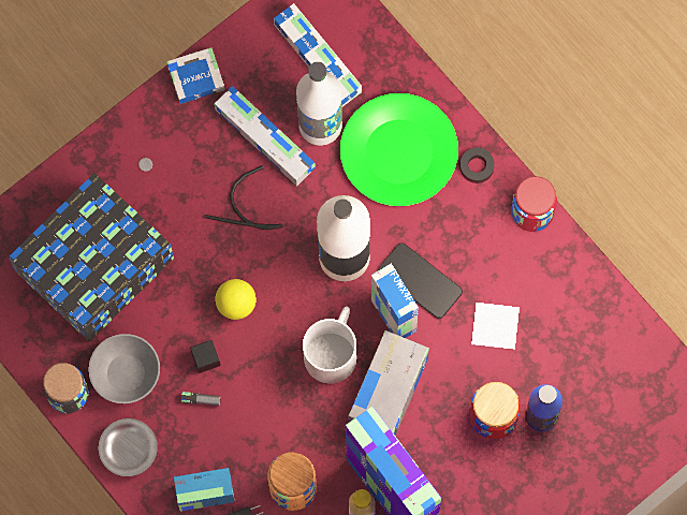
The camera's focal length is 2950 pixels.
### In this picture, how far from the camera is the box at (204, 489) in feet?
16.2 feet

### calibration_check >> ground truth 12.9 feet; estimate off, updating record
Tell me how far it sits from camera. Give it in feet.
12.9 feet

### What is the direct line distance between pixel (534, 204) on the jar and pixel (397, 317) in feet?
0.8 feet

